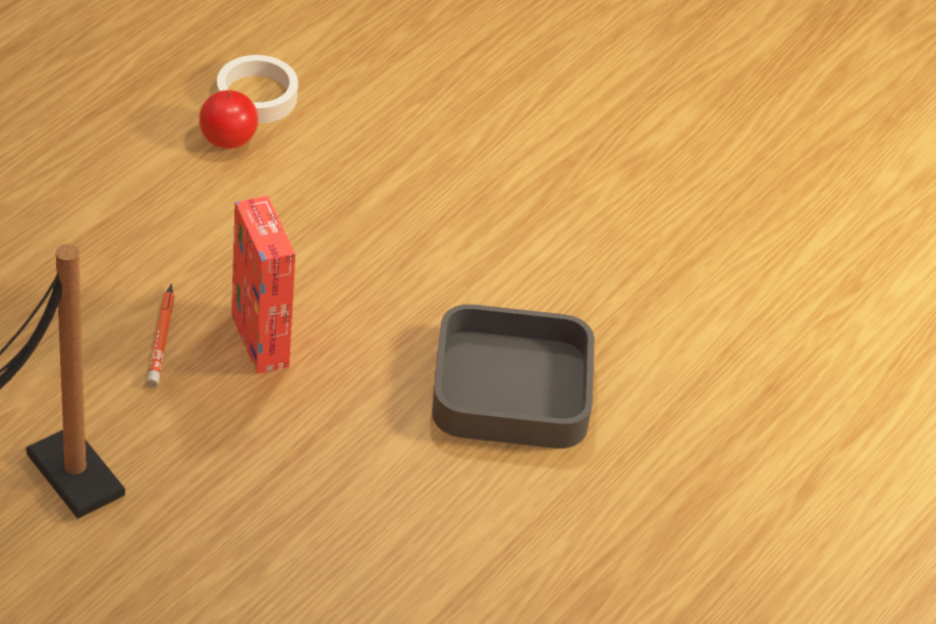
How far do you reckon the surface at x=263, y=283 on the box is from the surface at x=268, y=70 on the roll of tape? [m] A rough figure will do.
0.5 meters.
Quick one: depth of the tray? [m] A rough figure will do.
2.5 meters.
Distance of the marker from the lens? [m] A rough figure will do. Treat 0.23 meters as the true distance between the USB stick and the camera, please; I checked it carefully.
2.5 meters.
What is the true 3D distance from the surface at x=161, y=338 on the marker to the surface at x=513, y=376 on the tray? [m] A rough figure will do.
0.4 meters.
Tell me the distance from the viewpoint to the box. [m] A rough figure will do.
2.4 meters.
